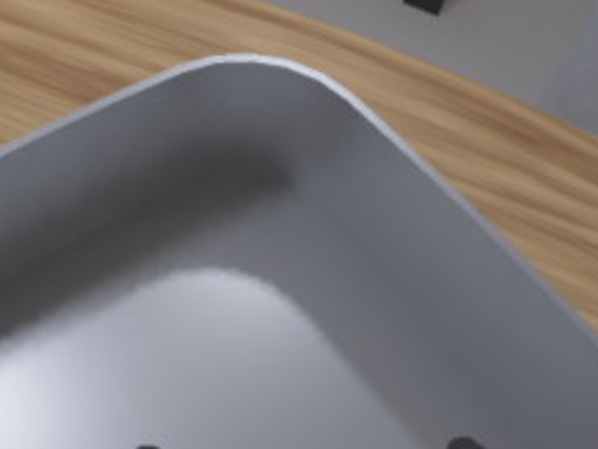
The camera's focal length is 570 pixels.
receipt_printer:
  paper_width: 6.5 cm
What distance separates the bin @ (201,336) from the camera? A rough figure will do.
approx. 21 cm
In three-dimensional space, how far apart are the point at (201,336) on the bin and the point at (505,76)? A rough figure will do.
approx. 150 cm
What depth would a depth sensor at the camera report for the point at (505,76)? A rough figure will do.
approx. 150 cm
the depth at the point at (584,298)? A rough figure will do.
approx. 25 cm
